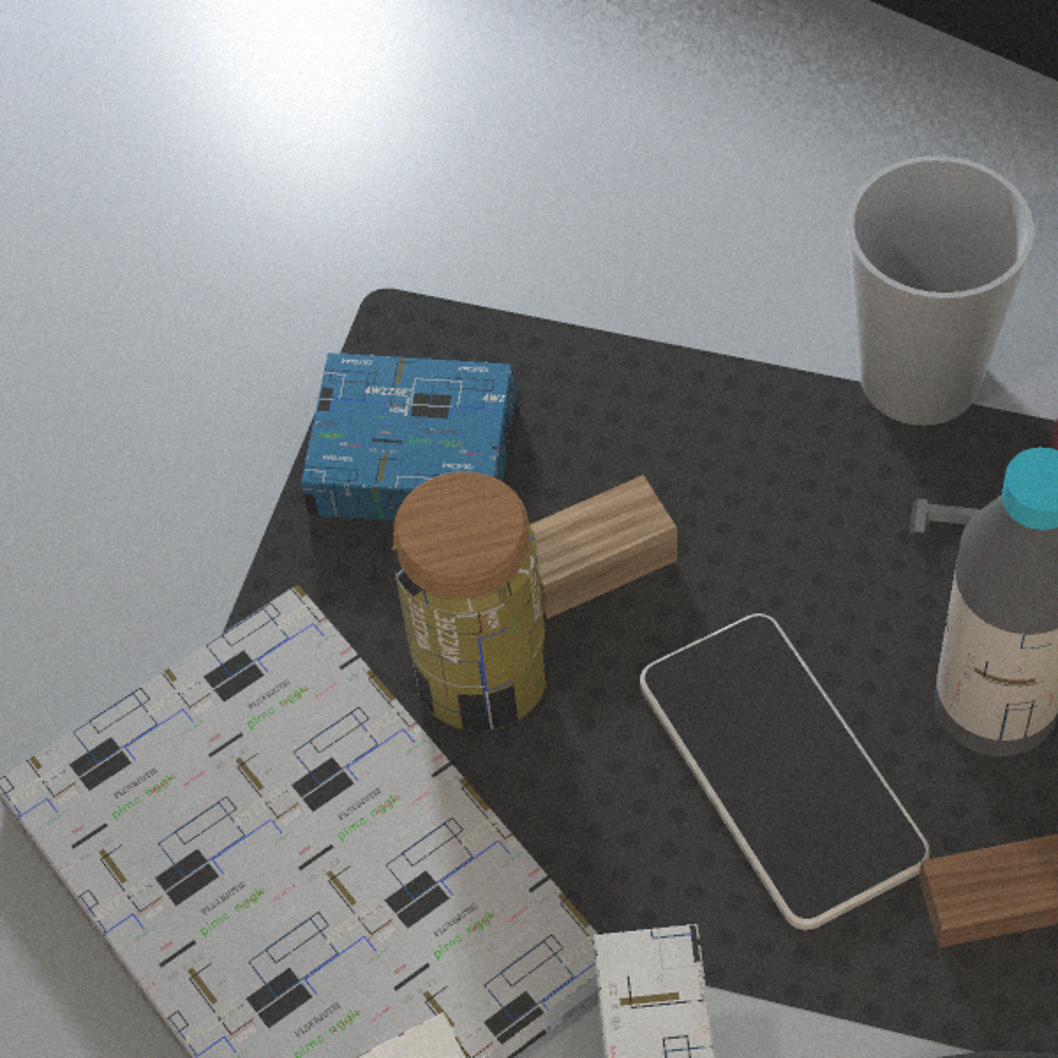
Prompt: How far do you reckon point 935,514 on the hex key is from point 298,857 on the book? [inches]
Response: approx. 13.2 in

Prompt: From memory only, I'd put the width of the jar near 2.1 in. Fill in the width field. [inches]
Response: approx. 2.3 in

